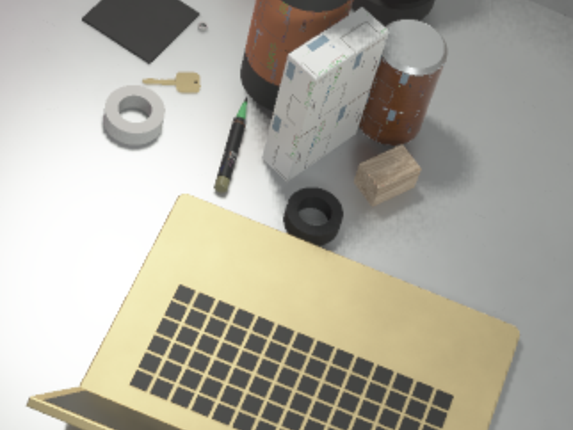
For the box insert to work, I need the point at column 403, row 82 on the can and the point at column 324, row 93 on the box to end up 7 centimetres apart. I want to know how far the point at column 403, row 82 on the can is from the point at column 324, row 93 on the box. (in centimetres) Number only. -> 9
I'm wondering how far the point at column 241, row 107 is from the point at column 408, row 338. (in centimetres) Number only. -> 29
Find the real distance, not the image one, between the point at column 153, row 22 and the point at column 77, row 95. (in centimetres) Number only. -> 12
